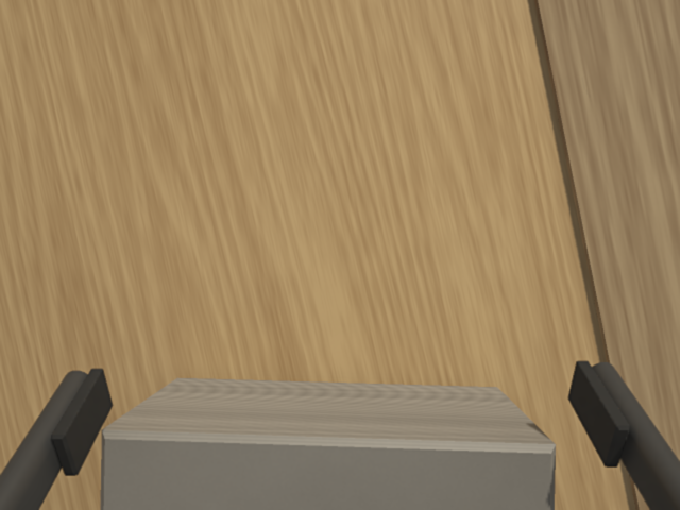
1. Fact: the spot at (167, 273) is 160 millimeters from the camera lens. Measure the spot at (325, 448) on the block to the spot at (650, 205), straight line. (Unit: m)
0.112 m
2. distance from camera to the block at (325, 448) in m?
0.109 m
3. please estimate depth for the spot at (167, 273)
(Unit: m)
0.16 m
